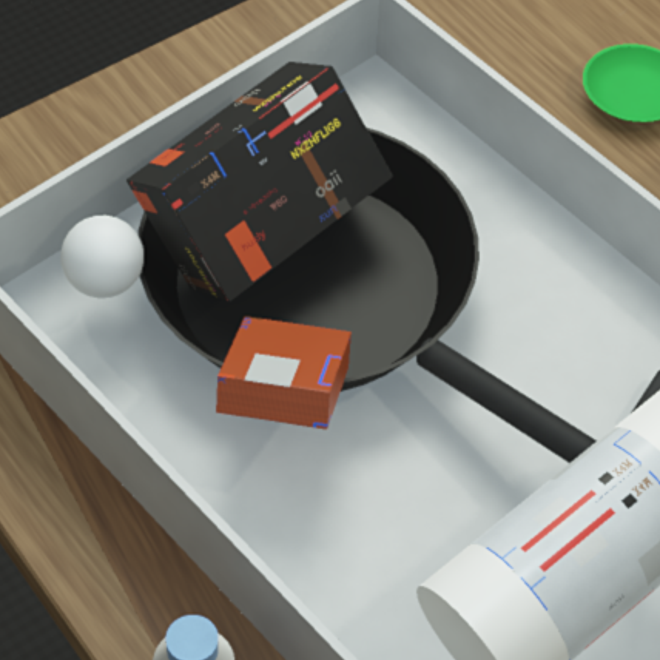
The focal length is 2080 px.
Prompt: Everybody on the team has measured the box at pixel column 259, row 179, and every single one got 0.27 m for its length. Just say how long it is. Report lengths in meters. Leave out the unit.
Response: 0.27

